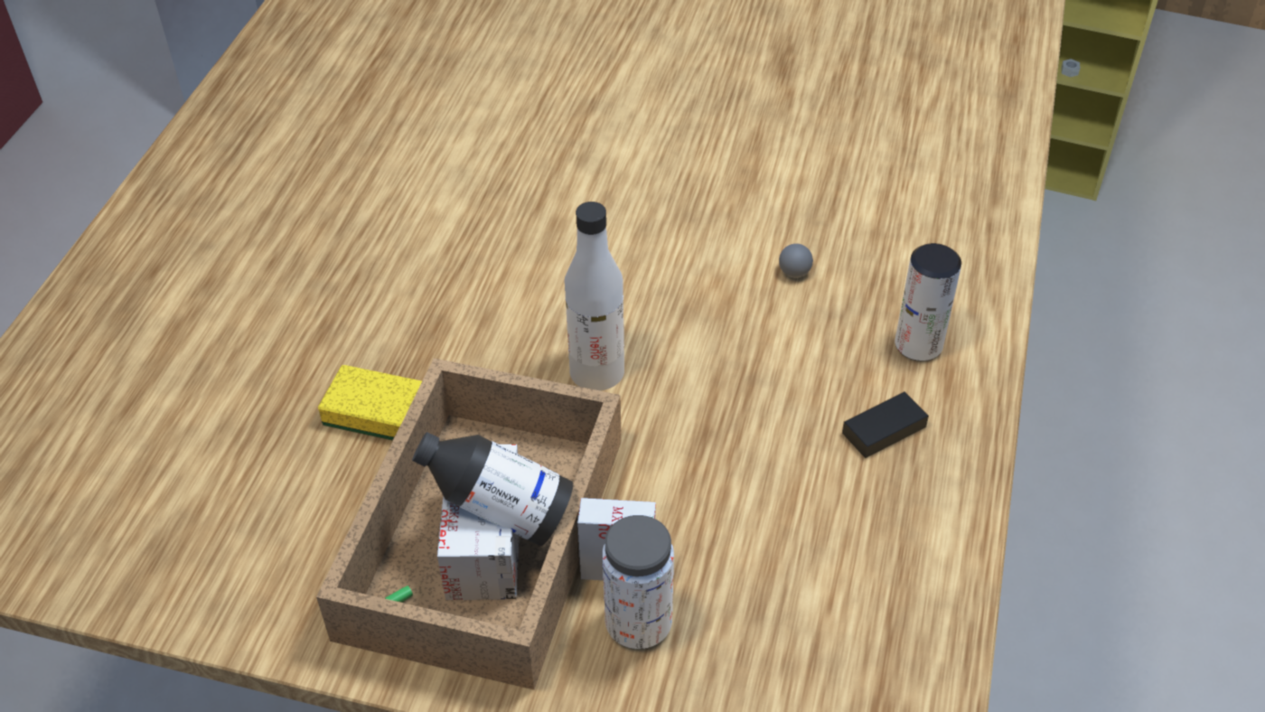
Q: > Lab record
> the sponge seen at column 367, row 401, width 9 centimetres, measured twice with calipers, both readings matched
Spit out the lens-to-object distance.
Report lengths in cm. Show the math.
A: Actual size ≈ 9.0 cm (from the question)
Edges: (325, 393), (407, 410)
Size in the image = √((407 - 325)² + (410 - 393)²) = 84 px
Focal length ≈ 1420 px
Distance = focal length · actual size / size in the image = 1420 · 9.0 / 84 = 152.1 cm
